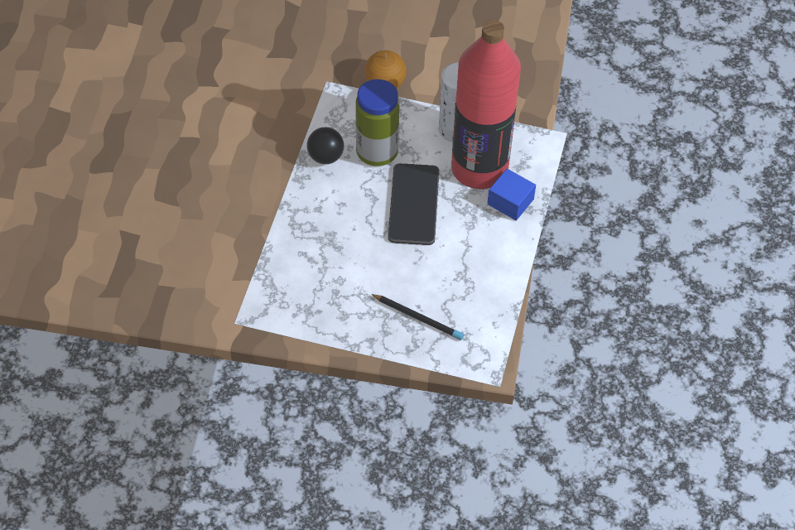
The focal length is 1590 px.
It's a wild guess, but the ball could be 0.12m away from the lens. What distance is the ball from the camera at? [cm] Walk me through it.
Actual size ≈ 5.5 cm
Endpoints: (312, 158), (338, 132)
Size in pixels = √((338 - 312)² + (158 - 132)²) = 37 px
Depth = focal length · actual size / size in pixels = 1590 · 5.5 / 37 = 236.4 cm
